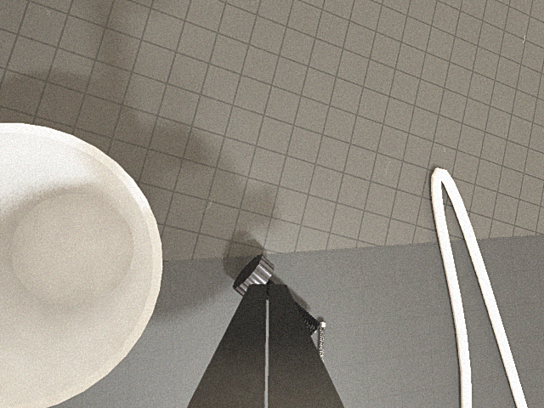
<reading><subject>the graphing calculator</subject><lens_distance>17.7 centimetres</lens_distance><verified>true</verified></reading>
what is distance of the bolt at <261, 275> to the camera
Approximately 20.1 centimetres.

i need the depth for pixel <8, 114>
Approximately 19.6 centimetres.

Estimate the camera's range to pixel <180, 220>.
Approximately 21.5 centimetres.

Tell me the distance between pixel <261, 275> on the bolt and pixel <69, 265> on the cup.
Approximately 9.8 centimetres.

